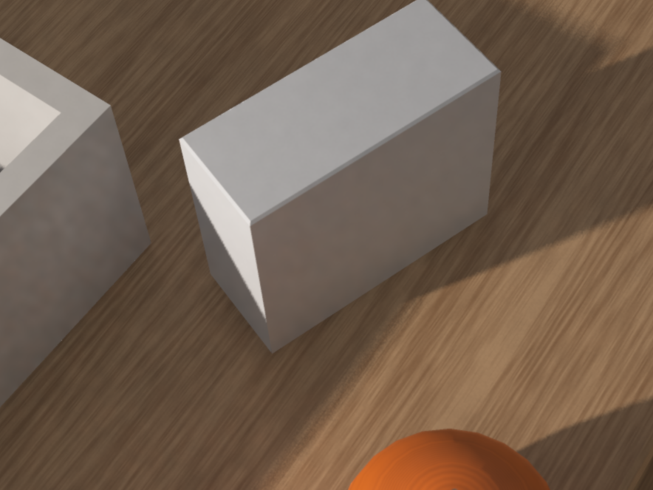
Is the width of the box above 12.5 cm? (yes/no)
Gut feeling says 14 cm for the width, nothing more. No
